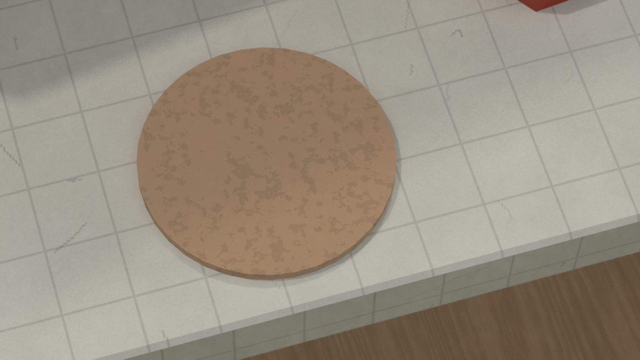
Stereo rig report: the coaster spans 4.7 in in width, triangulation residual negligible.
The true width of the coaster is 4.7 in.
